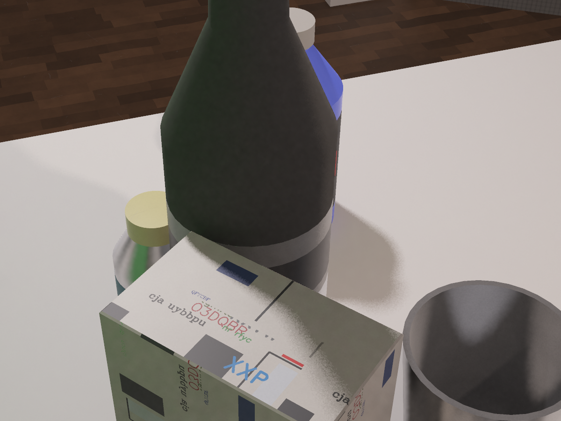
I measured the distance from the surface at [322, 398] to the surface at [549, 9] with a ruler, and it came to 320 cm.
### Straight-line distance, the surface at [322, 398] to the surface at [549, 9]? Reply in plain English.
It's 320 cm.

